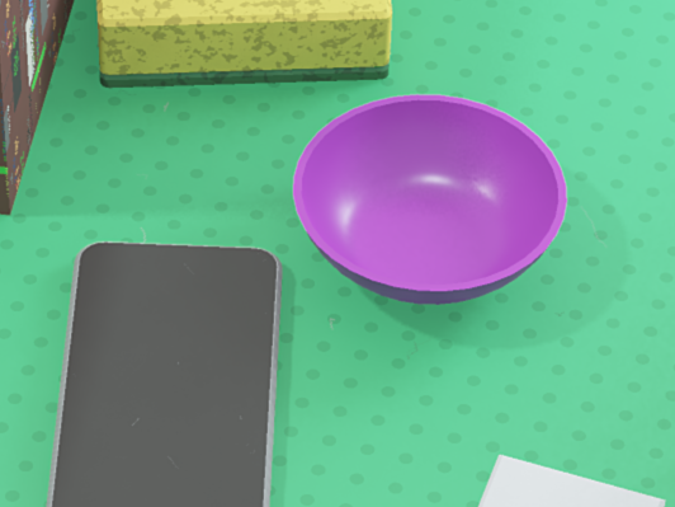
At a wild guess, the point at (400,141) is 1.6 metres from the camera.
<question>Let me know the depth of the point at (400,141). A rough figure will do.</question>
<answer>1.21 metres.</answer>
